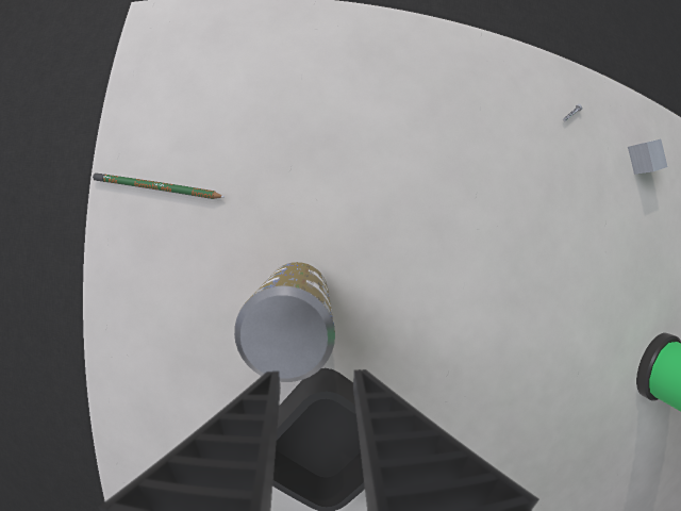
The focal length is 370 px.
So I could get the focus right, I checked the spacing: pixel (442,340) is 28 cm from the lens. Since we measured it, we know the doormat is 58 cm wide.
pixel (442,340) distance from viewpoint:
28 cm
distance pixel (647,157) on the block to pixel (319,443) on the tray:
40 cm
